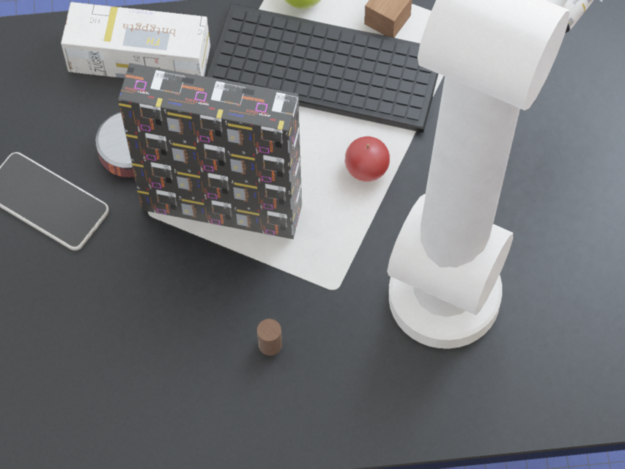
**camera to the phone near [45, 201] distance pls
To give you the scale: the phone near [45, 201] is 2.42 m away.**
2.42 m

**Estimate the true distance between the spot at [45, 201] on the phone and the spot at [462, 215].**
0.65 m

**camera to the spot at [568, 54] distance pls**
2.53 m

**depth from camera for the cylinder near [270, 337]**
2.28 m

